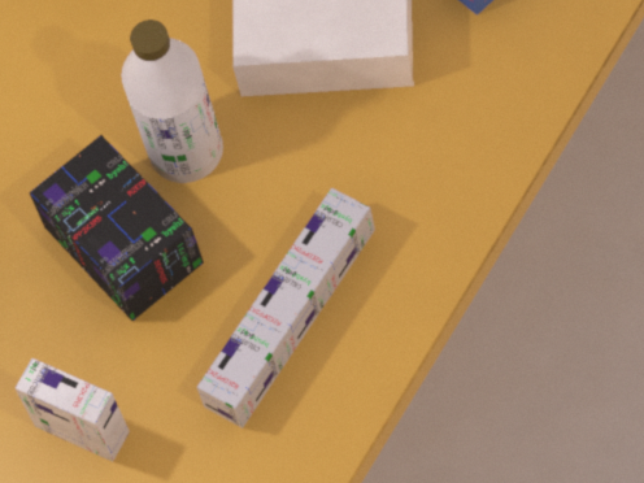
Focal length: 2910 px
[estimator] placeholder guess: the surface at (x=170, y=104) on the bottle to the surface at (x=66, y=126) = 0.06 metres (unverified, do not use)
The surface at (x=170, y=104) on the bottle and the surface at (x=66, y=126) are 0.18 metres apart.
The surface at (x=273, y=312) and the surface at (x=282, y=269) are 0.04 metres apart.
